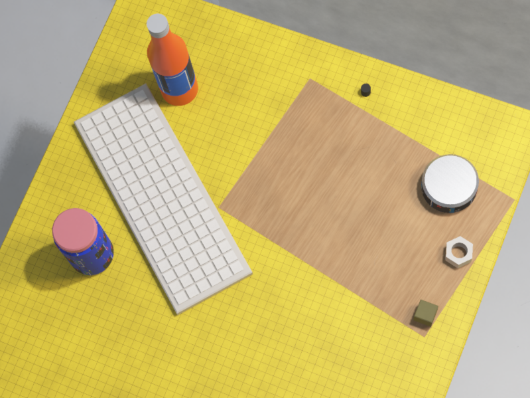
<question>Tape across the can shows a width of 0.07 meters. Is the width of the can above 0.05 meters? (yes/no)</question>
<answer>yes</answer>
